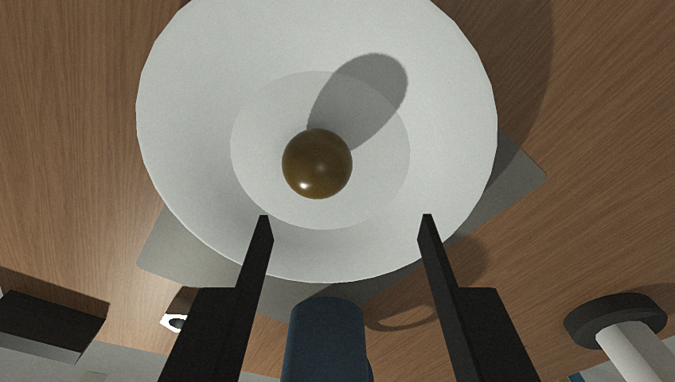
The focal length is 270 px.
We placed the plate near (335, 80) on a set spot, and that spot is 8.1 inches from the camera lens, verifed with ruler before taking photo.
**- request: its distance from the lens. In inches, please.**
8.1

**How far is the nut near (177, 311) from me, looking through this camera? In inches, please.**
14.6

